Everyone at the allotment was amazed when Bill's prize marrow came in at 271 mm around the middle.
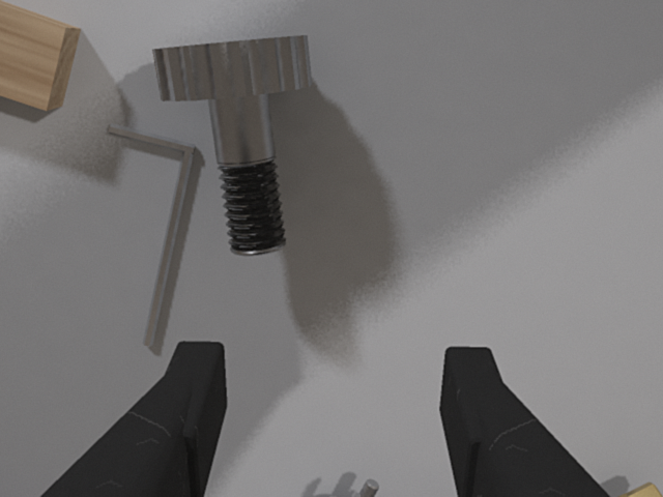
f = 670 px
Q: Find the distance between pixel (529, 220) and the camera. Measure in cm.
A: About 20.7cm.
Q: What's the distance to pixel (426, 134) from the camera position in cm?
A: About 19.7cm.
